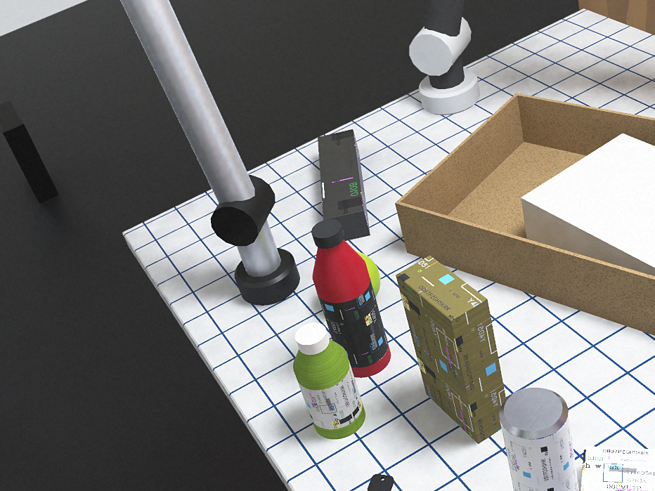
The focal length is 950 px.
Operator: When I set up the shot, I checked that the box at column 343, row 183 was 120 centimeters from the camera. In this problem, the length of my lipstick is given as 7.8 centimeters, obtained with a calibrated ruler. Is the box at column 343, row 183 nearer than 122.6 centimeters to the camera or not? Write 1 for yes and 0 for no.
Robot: 1
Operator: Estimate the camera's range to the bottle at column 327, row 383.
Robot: 87.4 centimeters.
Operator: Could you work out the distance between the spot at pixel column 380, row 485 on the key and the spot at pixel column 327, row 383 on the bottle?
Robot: 10.2 centimeters.
